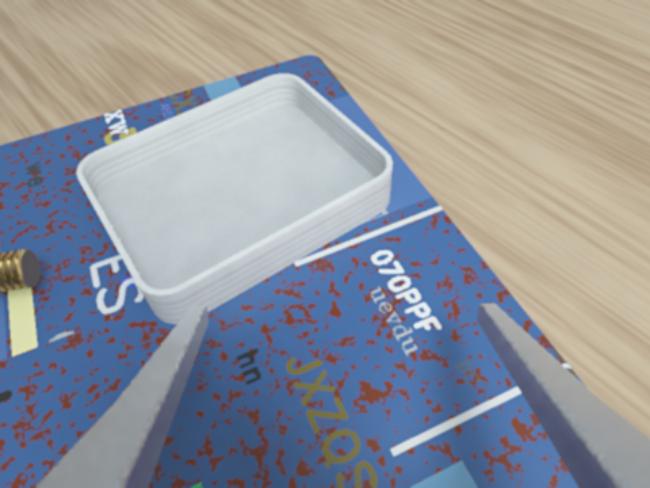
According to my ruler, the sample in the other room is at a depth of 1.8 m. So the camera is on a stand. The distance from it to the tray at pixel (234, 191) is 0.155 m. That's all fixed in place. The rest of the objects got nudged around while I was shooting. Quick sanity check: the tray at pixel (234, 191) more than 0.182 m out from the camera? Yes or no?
no
